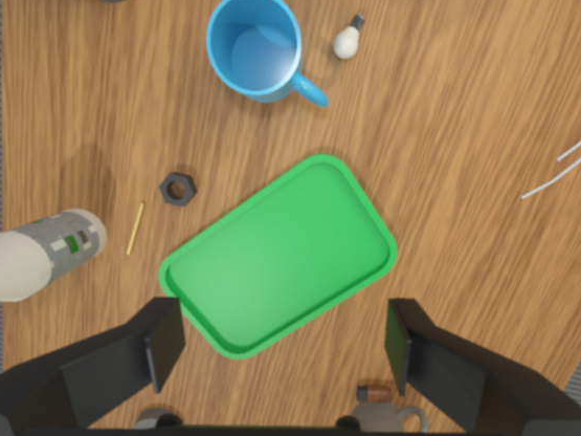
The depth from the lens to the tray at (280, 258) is 40.3 centimetres.
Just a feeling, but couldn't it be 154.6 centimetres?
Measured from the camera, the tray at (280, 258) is 40.3 centimetres away.
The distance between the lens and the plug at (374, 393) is 42.8 centimetres.
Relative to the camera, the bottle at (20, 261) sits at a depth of 29.4 centimetres.
